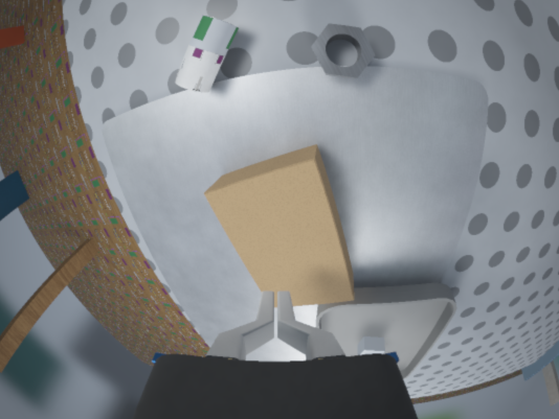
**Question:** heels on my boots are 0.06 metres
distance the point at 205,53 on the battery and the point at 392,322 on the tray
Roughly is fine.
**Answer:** 0.32 metres

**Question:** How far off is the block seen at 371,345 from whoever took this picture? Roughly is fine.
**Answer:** 0.25 metres

